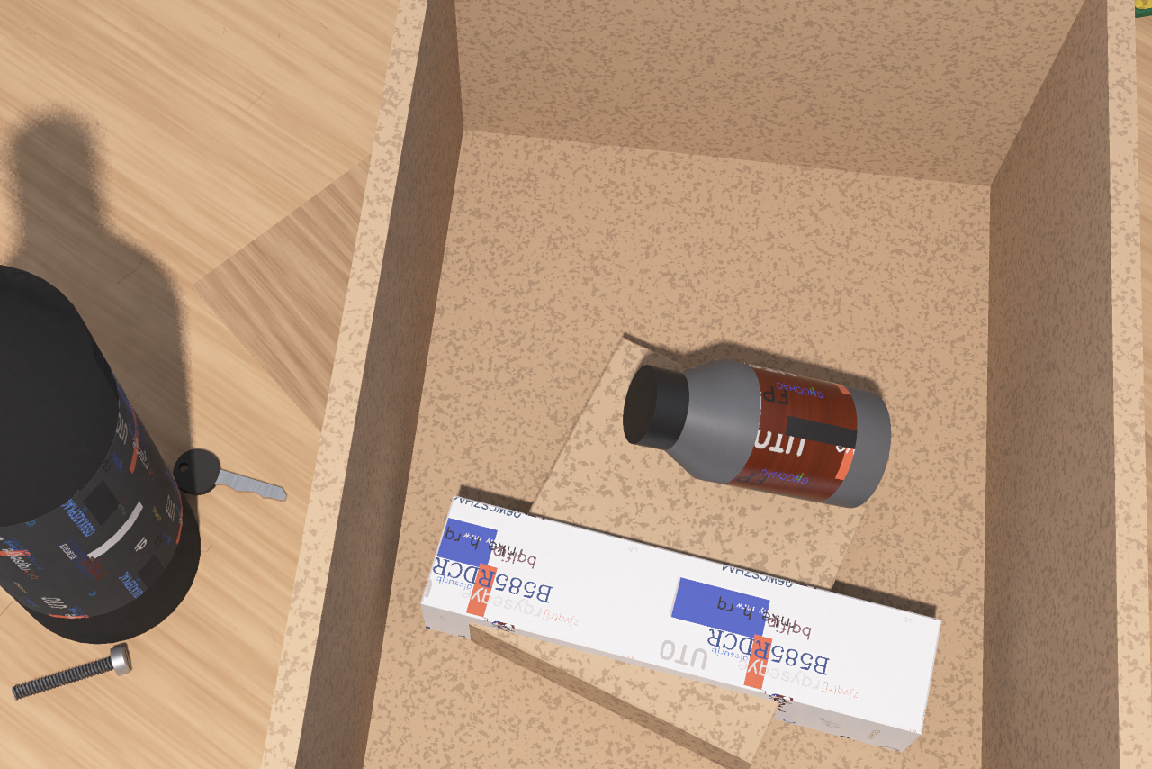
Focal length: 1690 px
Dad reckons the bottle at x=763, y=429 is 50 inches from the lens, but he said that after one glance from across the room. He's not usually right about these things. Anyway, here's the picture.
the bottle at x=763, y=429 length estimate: 4 inches.
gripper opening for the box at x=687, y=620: 1.8 inches.
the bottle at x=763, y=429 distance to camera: 24.3 inches.
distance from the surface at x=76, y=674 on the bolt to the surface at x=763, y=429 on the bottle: 11.2 inches.
